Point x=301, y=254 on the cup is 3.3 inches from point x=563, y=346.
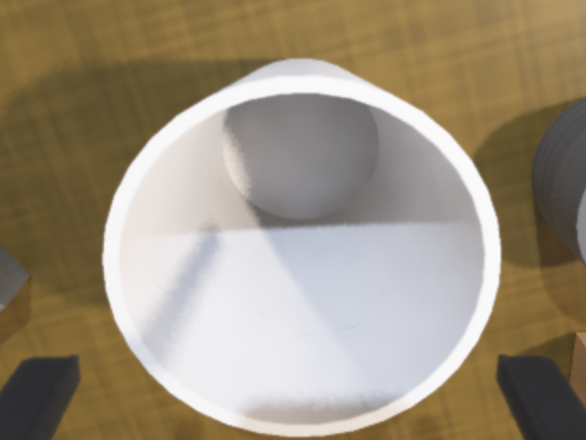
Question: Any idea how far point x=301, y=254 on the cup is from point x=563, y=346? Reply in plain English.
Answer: I get 3.3 inches.

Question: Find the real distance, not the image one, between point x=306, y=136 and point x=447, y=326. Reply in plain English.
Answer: It comes to 2.6 inches.

